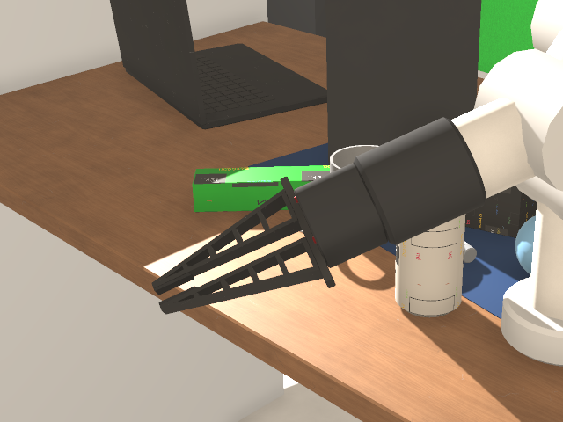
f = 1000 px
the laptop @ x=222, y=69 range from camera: 159 centimeters
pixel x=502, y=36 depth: 412.8 centimeters
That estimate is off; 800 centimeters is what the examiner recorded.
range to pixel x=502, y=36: 800 centimeters
